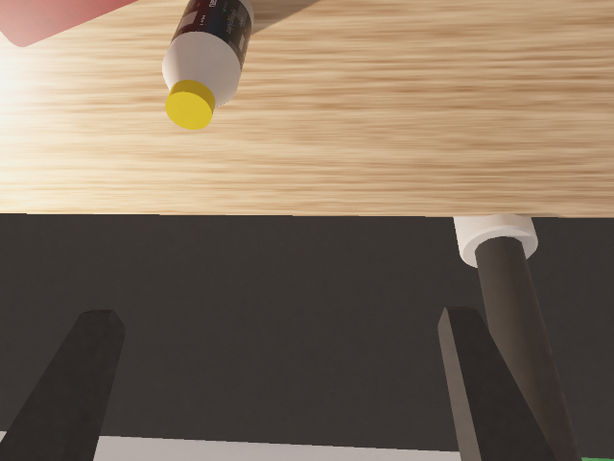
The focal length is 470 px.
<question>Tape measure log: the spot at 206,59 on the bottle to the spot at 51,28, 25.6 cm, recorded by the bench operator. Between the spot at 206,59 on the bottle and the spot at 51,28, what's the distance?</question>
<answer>According to the information above, 25.6 cm.</answer>
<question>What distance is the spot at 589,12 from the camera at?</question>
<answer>50 cm.</answer>
